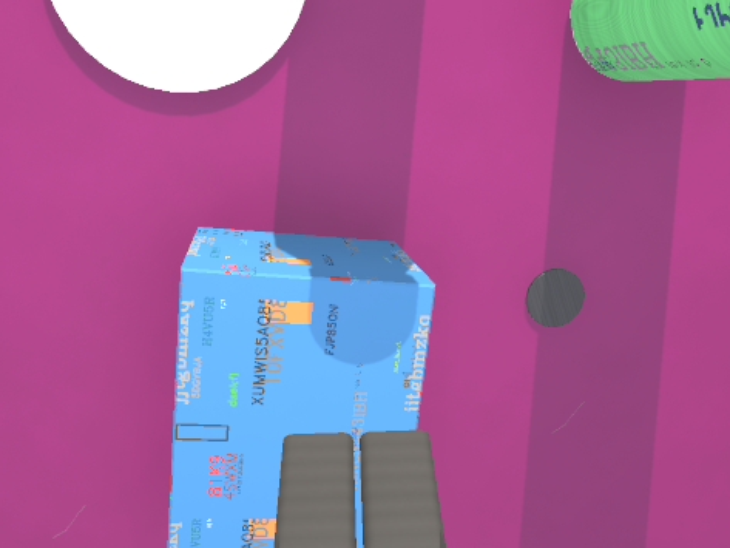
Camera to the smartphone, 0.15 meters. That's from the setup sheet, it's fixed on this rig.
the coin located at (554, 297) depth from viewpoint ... 0.31 meters
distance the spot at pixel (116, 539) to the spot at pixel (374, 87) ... 0.22 meters
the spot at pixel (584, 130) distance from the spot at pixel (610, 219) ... 0.04 meters
